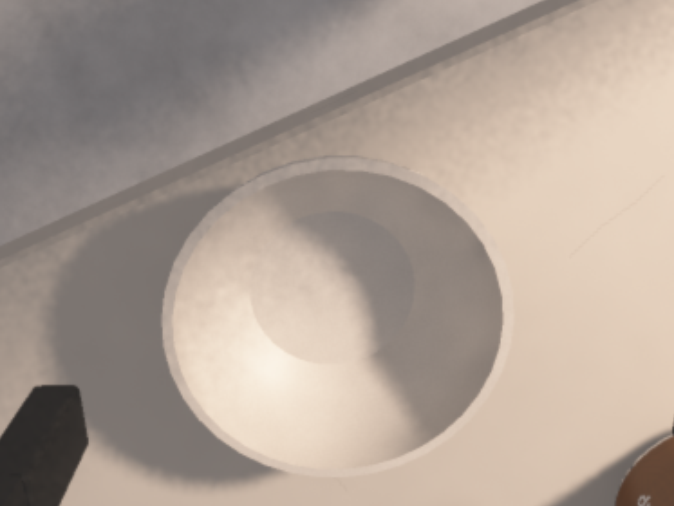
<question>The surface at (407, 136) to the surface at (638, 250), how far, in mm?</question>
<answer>Roughly 83 millimetres.</answer>
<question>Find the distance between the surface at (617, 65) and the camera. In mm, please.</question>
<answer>I'd estimate 224 millimetres.</answer>
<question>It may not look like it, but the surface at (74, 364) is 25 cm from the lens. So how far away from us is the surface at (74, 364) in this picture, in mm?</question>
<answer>250 millimetres.</answer>
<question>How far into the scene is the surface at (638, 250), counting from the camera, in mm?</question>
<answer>It's 248 millimetres away.</answer>
